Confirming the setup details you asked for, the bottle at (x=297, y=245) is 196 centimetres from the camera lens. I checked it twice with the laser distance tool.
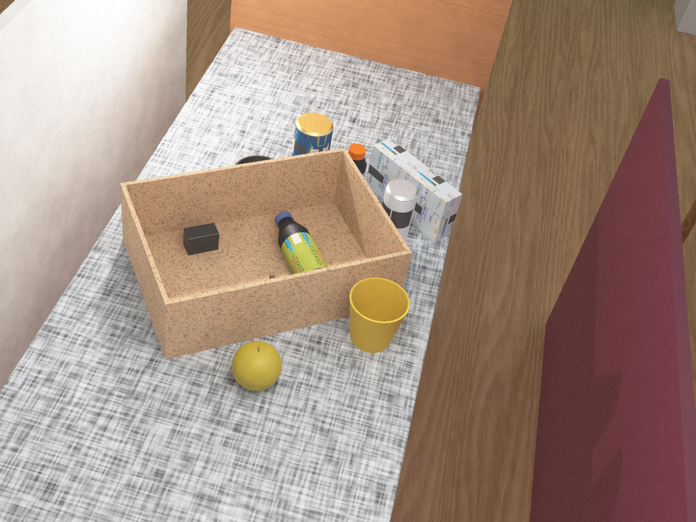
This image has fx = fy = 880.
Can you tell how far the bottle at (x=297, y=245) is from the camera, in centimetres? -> 196 centimetres
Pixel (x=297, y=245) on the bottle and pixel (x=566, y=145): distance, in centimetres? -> 251 centimetres
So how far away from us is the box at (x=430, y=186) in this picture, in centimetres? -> 208 centimetres
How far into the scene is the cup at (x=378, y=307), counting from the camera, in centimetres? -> 190 centimetres
